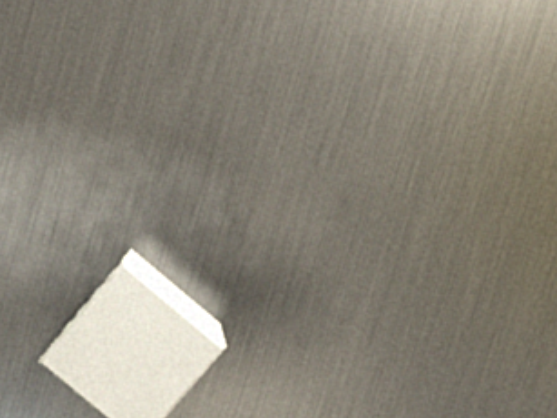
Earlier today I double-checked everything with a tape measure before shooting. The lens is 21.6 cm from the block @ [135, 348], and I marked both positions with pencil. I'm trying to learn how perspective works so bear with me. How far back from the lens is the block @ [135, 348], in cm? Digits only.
21.6
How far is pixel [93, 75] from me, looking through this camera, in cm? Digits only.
24.9
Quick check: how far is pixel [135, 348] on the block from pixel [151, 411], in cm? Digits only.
1.9
